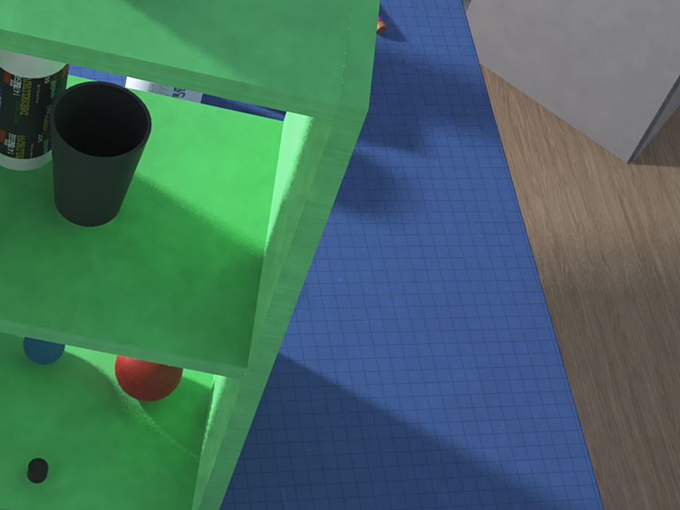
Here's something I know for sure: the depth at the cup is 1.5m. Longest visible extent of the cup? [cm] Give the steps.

Depth: about 150.0 cm (as stated)
Edge pixels: (62, 215), (115, 84)
Size in the image = sqrt((115 - 62)^2 + (215 - 84)^2) = 141 px
Focal length: about 1590 px
Real size = depth * size in the image / focal length = 150.0 * 141 / 1590 = 13.3 cm
